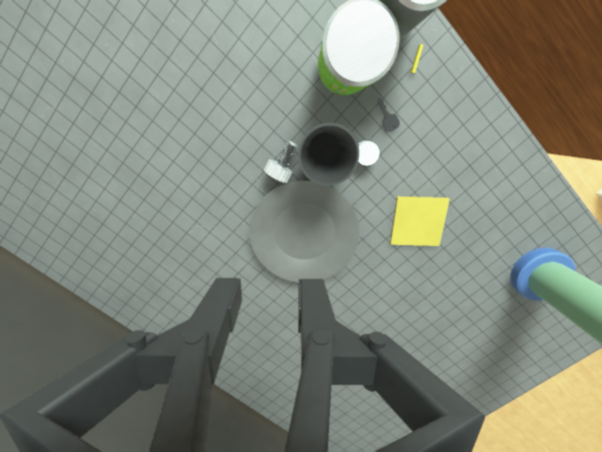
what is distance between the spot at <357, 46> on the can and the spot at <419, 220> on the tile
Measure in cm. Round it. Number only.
27
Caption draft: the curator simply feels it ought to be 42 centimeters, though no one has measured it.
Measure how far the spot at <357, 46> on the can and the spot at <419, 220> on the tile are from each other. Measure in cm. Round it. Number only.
27
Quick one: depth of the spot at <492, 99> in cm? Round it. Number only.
39
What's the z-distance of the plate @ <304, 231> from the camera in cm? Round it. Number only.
45
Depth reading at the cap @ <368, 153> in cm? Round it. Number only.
39
